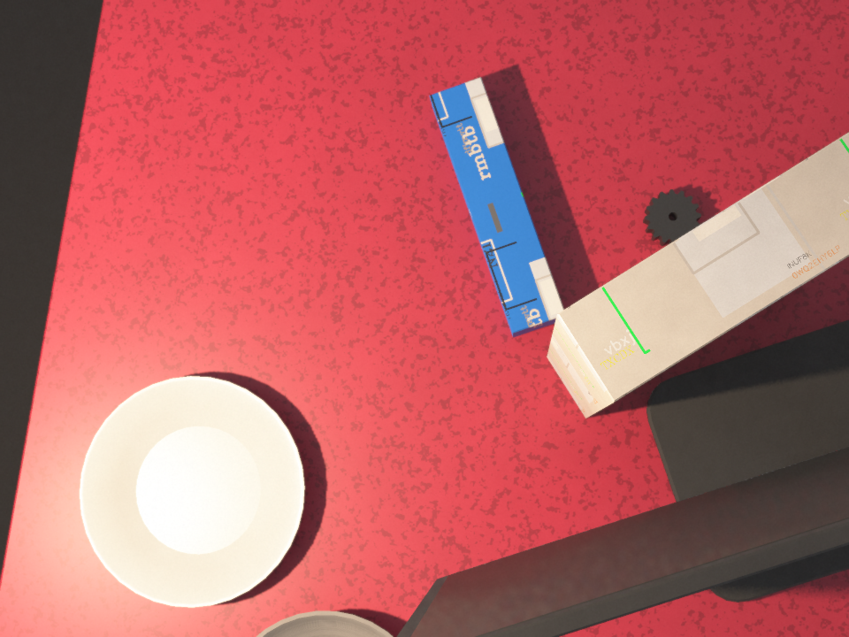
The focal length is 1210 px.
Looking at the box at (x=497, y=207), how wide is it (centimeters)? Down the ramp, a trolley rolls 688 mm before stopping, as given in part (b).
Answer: 4.2
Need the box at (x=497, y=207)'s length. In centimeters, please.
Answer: 19.3
